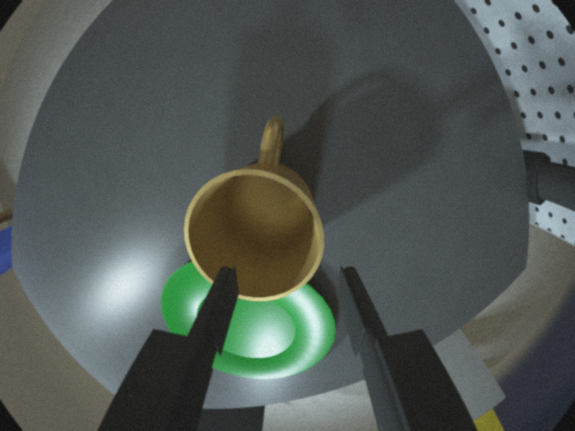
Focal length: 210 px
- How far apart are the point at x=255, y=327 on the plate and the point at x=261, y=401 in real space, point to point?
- About 272 mm.
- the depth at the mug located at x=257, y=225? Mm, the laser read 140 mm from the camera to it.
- 140 mm.
